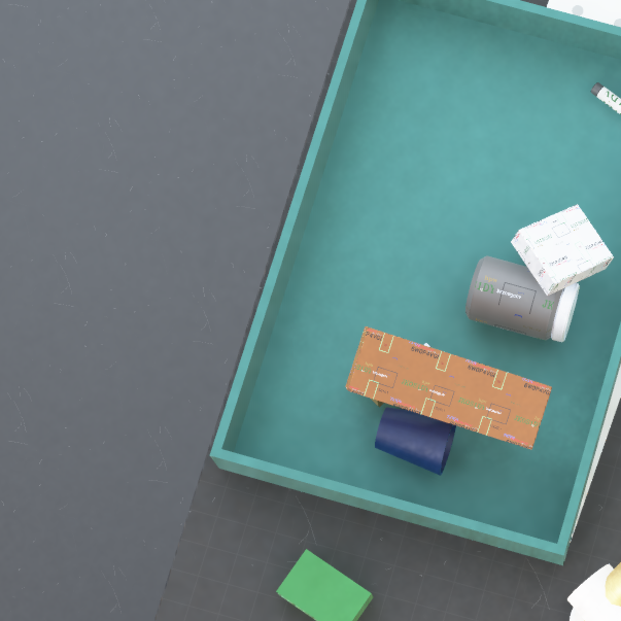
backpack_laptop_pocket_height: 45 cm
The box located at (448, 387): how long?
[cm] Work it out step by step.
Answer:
Depth ≈ 240.1 cm
Edge pixels: (354, 357), (540, 418)
Apparent span = √((540 − 354)² + (418 − 357)²) = 196 px
Focal length ≈ 2260 px
Actual span = depth × apparent span / focal length = 240.1 × 196 / 2260 = 20.8 cm
